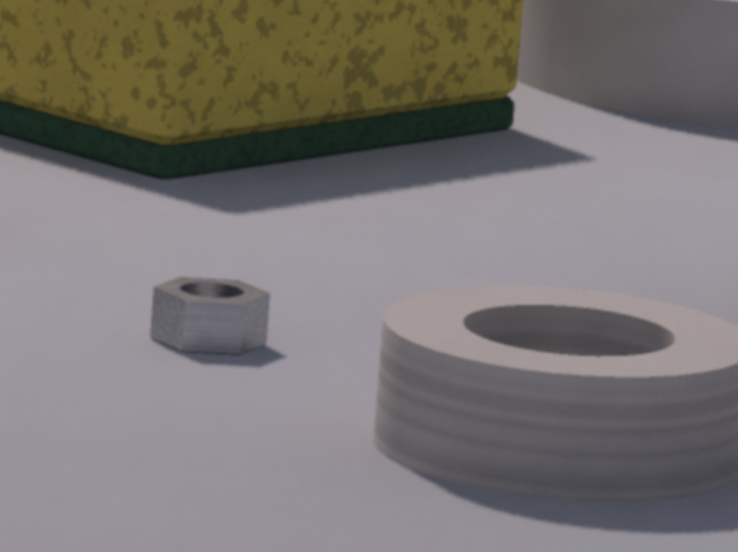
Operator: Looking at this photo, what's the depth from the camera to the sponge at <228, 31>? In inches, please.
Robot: I'd estimate 47.9 in.
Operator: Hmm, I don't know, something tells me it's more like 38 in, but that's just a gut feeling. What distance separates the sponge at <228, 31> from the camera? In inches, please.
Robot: It's roughly 47.9 in from the lens.
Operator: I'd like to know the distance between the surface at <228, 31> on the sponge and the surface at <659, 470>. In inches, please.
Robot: ~8.5 in
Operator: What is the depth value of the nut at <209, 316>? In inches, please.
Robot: I'd say 43 in.
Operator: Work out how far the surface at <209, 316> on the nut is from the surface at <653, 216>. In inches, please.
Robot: Just about 5.8 in.
